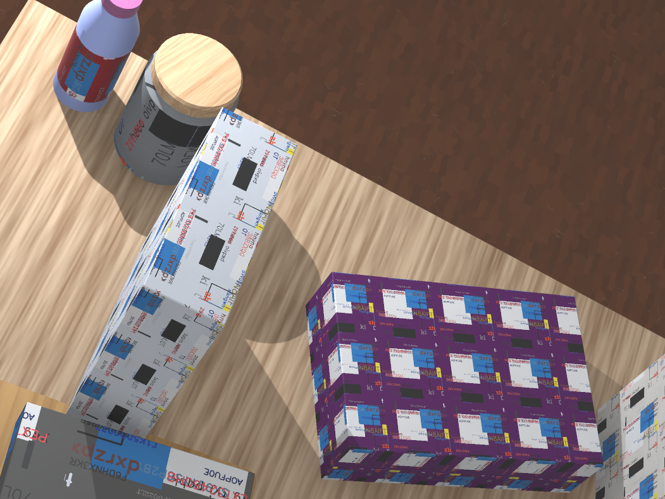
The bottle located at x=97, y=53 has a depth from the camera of 55 inches.
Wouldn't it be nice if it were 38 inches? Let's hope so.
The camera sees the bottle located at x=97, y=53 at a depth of 55 inches.
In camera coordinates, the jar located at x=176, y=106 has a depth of 53.8 inches.
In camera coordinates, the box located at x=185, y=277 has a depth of 46.3 inches.
